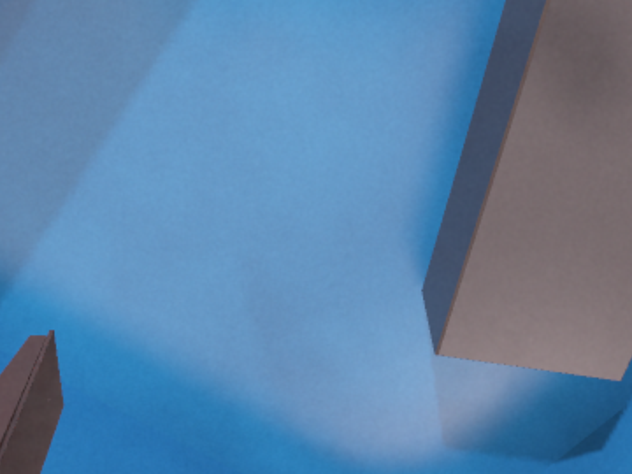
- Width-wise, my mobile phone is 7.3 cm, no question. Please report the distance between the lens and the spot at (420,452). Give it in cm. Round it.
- 23 cm.
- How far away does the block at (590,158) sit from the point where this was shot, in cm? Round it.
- 16 cm.
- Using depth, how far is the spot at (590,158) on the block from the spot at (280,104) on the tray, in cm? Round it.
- 7 cm.
